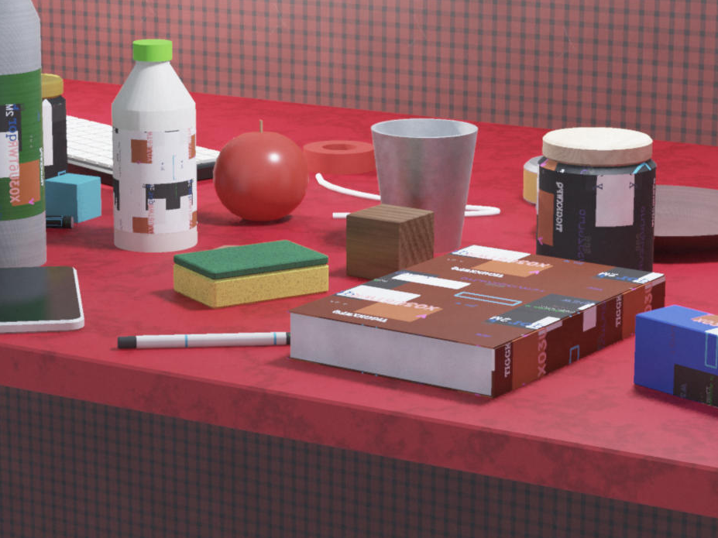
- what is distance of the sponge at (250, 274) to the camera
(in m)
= 1.68
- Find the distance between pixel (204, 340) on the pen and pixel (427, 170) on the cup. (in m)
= 0.31
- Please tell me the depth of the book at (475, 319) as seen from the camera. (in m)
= 1.52
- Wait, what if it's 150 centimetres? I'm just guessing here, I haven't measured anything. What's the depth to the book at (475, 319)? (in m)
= 1.52
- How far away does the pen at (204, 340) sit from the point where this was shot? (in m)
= 1.57
